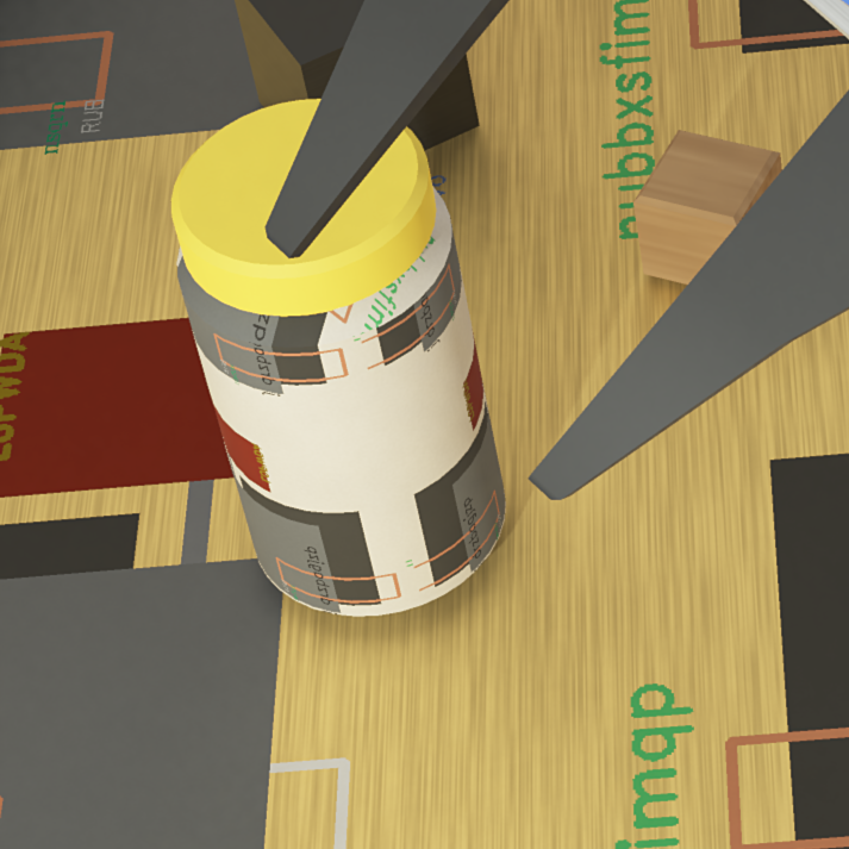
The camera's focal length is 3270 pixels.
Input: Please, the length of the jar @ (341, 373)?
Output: Somewhere around 12.2 centimetres.
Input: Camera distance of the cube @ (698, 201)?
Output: I'd say 80.3 centimetres.
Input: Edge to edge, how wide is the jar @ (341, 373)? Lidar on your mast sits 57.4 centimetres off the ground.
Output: My estimate is 5.8 centimetres.
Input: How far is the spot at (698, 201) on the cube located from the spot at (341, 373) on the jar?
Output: ~14 centimetres
